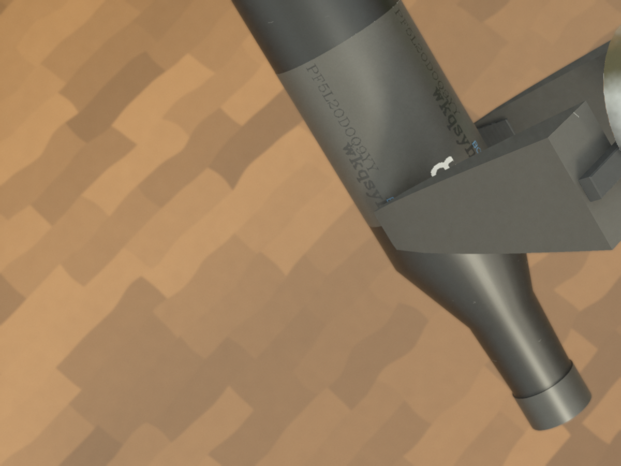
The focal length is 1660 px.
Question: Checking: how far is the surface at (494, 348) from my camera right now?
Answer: 70.5 cm

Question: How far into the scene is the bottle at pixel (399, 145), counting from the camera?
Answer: 66.5 cm

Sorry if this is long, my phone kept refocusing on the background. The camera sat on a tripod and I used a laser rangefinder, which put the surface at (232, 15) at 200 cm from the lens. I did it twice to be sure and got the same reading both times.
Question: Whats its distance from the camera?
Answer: 200 cm

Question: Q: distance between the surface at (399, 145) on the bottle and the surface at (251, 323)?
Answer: 120.8 cm

